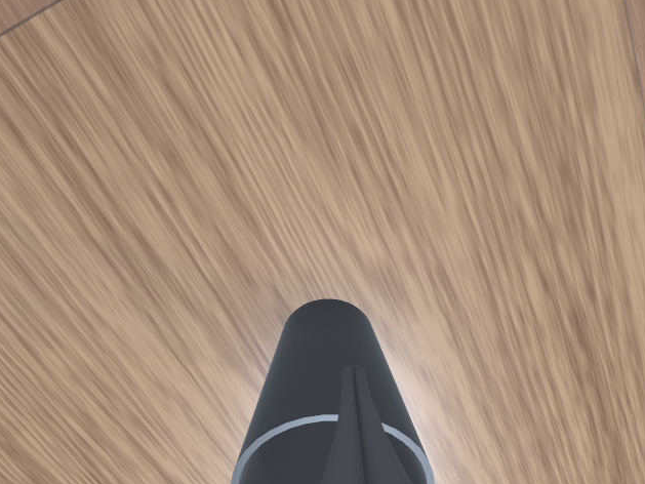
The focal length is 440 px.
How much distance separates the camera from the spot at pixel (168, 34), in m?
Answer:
0.21
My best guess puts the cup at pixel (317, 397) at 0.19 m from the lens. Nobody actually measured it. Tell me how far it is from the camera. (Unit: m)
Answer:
0.173
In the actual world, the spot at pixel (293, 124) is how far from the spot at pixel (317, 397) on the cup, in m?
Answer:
0.134
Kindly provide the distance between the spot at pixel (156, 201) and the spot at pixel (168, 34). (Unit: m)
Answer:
0.085
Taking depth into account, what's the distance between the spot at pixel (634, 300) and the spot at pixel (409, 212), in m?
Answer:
0.153
